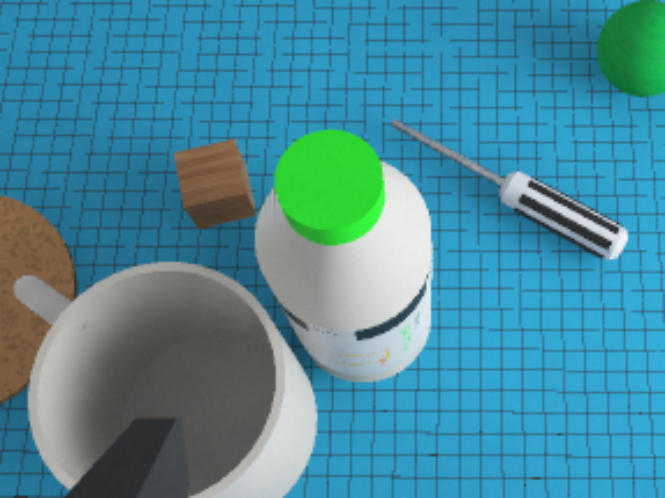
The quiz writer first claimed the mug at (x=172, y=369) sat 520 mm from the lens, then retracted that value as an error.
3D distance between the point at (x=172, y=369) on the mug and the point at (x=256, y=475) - 97 mm
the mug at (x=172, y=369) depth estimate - 395 mm
